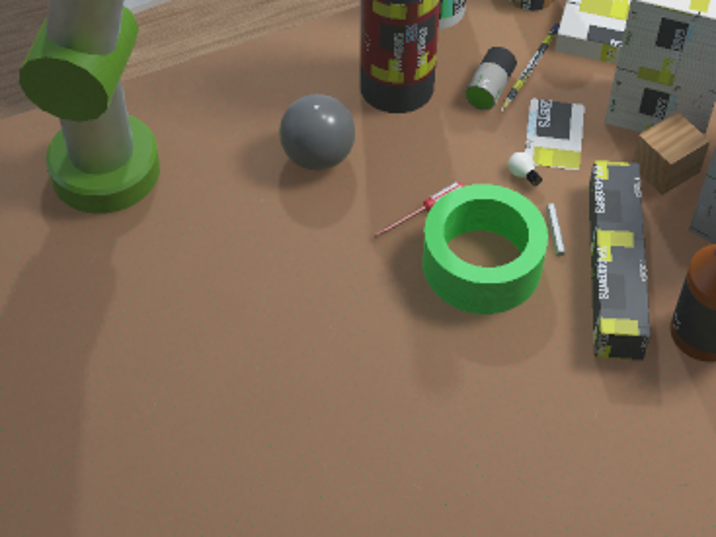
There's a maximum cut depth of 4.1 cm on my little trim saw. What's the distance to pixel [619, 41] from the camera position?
135.1 cm
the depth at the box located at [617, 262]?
117.6 cm
